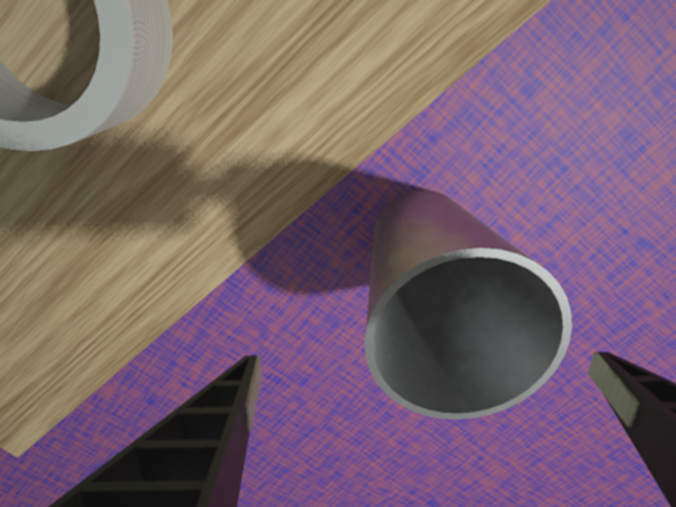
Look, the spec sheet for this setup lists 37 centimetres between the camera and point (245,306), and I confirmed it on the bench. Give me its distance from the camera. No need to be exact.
37 centimetres from the camera.
